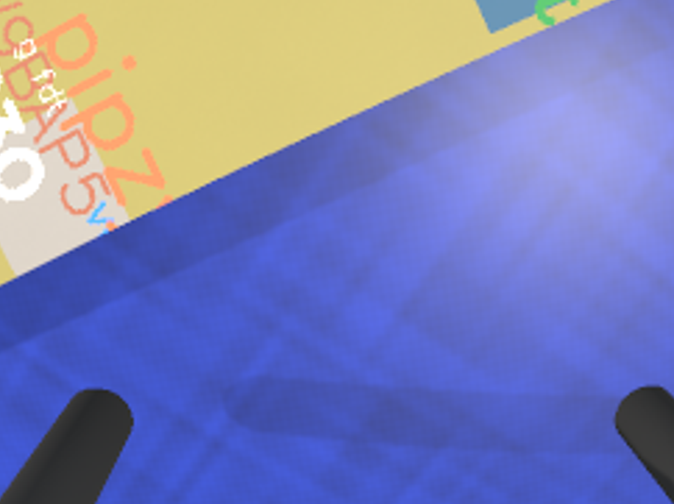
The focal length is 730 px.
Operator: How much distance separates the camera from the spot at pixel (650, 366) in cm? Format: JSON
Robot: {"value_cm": 12.5}
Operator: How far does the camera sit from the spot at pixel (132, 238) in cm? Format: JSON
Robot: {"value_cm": 11.9}
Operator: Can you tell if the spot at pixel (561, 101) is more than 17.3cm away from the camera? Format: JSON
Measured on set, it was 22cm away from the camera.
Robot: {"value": true}
